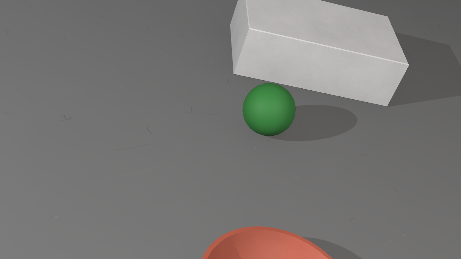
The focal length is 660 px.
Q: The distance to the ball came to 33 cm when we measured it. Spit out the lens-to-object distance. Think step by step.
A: Distance from the camera: about 33.0 cm (given)
There's nothing to calculate: the depth is 33.0 cm.
